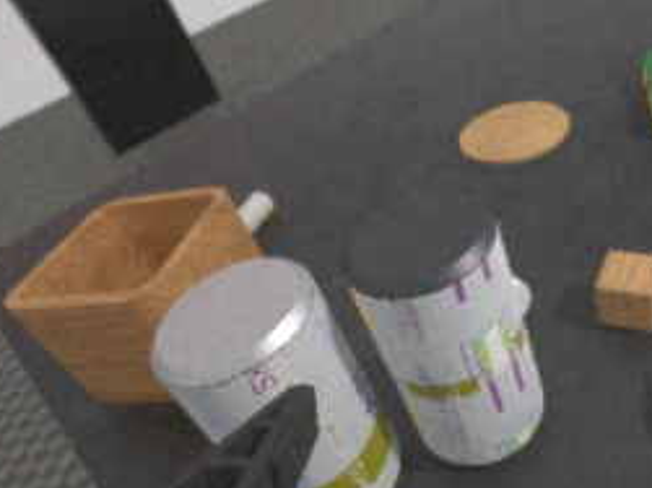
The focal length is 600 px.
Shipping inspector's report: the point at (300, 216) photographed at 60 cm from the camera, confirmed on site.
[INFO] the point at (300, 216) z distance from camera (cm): 60
